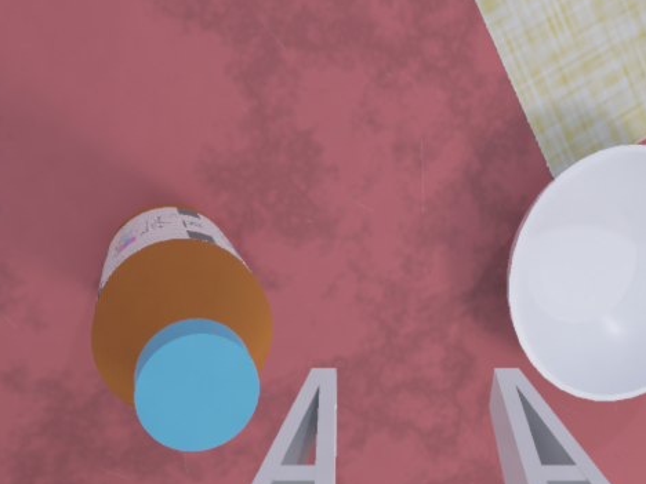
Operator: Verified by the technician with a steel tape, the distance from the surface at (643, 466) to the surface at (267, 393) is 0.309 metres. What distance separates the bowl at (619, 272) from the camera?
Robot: 0.498 metres
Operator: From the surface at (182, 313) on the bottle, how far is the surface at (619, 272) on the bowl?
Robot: 0.364 metres
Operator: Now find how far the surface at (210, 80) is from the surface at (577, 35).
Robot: 0.249 metres
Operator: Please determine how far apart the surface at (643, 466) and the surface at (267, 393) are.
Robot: 0.309 metres
